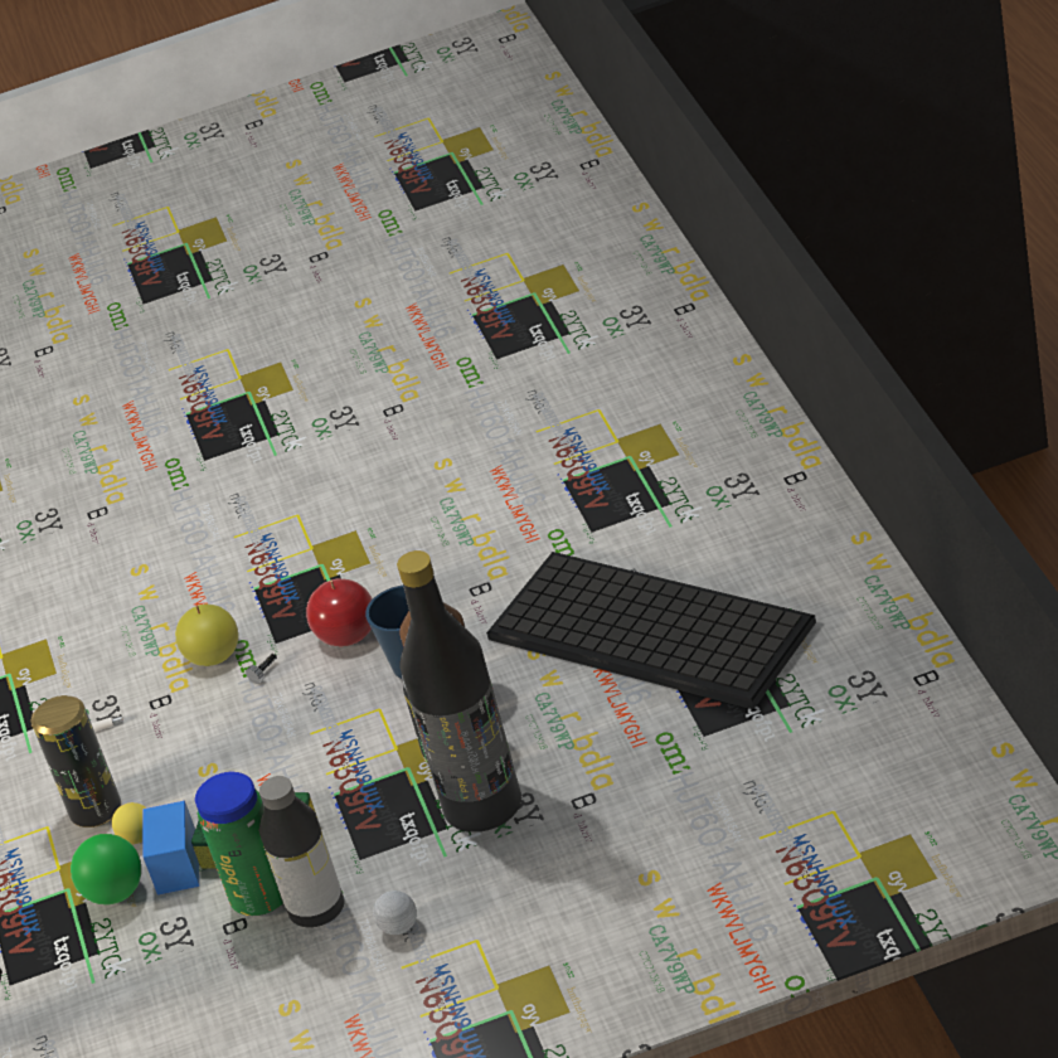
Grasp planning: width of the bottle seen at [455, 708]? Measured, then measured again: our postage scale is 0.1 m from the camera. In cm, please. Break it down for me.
Depth ≈ 278.3 cm
Opposite edges: (411, 702), (489, 679)
Apparent size = √((489 - 411)² + (702 - 679)²) = 81 px
Focal length ≈ 3090 px
Actual size = depth · apparent size / focal length = 278.3 · 81 / 3090 = 7.3 cm
